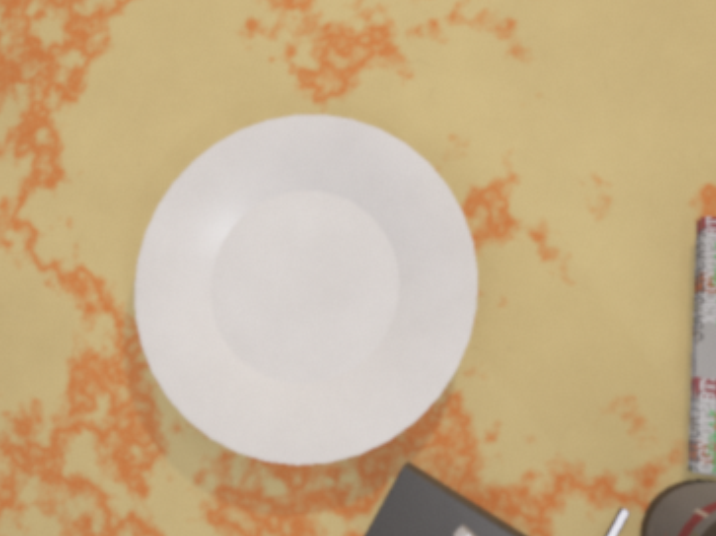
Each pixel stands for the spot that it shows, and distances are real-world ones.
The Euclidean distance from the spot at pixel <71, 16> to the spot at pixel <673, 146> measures 36.7 centimeters.
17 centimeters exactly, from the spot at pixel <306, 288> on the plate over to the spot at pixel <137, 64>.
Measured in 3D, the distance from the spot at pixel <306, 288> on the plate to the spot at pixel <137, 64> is 17 centimeters.
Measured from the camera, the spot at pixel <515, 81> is 39.6 centimeters away.
